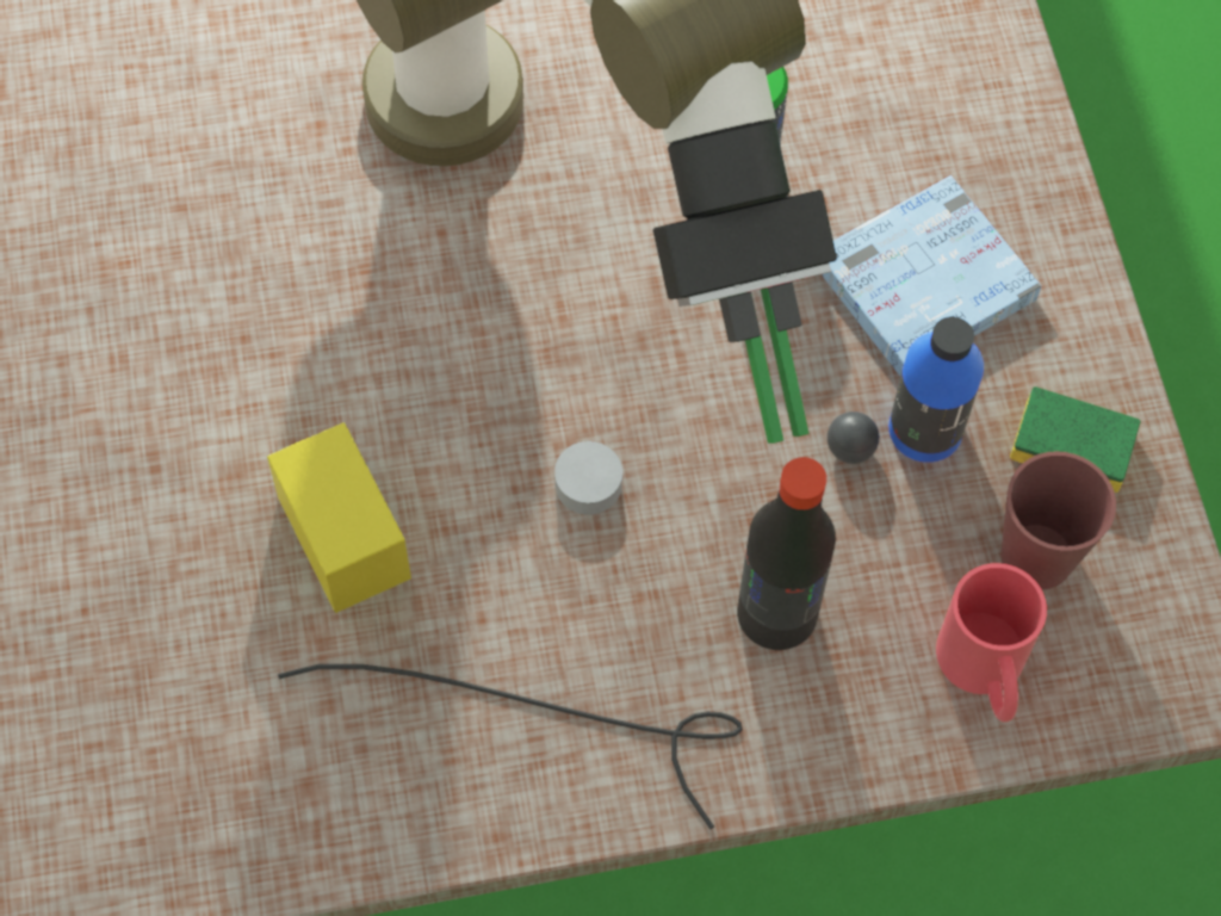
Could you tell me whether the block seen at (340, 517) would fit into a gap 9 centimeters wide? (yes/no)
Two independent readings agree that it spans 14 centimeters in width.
No.
